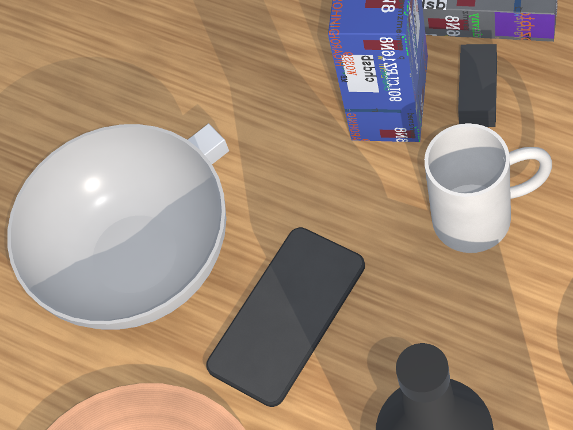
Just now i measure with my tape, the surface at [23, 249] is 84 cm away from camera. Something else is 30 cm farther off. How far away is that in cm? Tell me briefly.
It works out to 114 cm.

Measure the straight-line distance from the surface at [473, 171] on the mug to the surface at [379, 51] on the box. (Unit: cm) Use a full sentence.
As the crow flies, the surface at [473, 171] on the mug to the surface at [379, 51] on the box is 10.4 cm.

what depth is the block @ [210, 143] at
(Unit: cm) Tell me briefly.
Measured from the camera, the block @ [210, 143] is 87.7 cm away.

